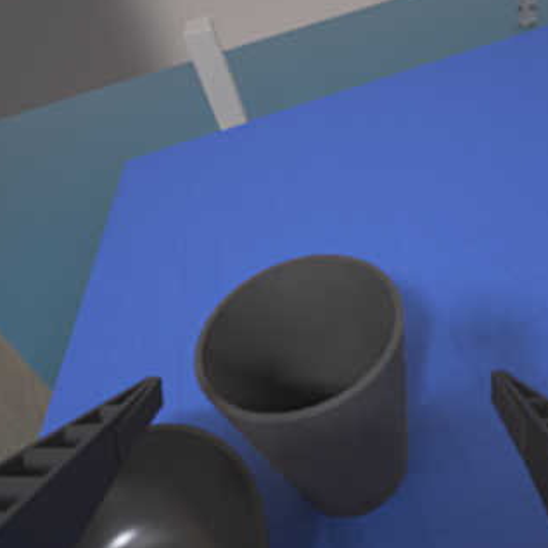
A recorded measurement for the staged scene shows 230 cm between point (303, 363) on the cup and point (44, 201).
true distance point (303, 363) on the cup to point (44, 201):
230 cm
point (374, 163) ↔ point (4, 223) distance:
214.4 cm
